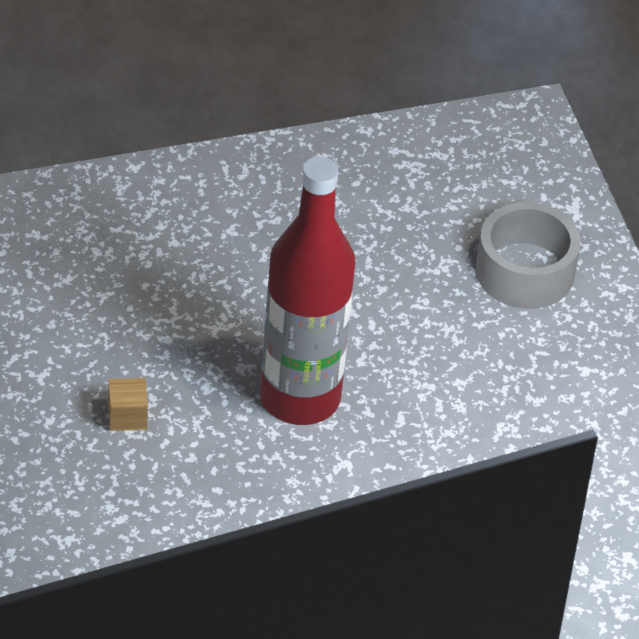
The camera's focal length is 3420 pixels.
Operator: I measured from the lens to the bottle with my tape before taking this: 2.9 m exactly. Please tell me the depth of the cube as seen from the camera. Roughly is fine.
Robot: About 3 m
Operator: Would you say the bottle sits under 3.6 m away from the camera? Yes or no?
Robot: Yes
